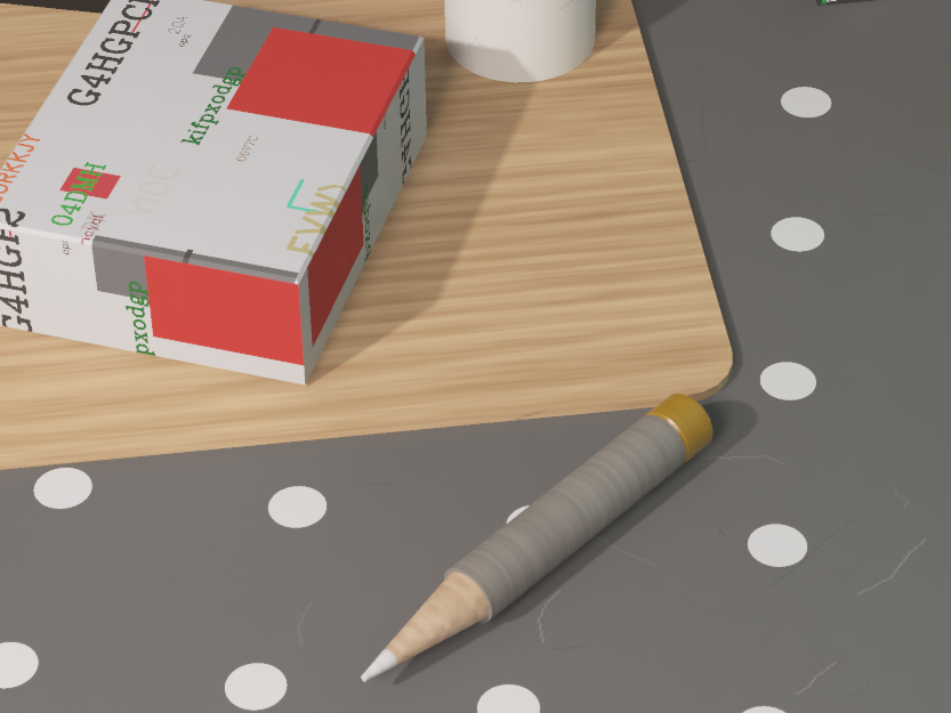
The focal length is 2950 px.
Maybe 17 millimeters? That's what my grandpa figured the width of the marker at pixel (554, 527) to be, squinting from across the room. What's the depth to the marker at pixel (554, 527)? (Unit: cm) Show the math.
Actual span ≈ 1.2 cm
Endpoints: (513, 519), (552, 568)
Span in the image = √((552 - 513)² + (568 - 519)²) = 63 px
Distance from the camera = focal length · actual span / span in the image = 2950 · 1.2 / 63 = 56.2 cm
